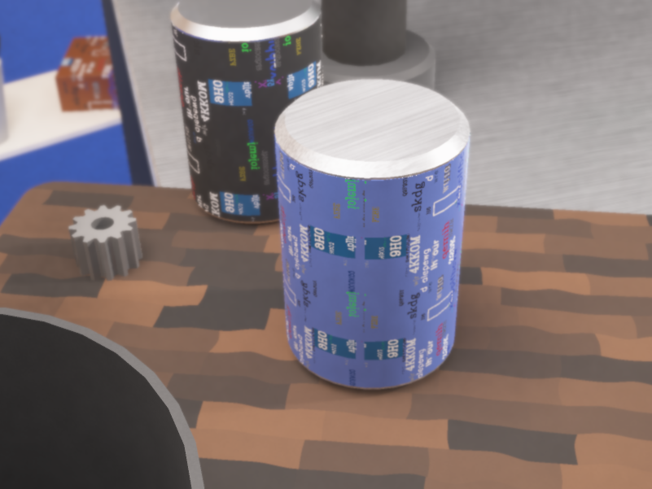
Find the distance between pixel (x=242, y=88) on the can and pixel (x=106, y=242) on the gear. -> Straight line: 0.098 metres.
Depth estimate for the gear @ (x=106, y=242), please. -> Approximately 0.433 metres.
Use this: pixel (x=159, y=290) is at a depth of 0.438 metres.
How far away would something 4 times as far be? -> It works out to 1.752 metres.
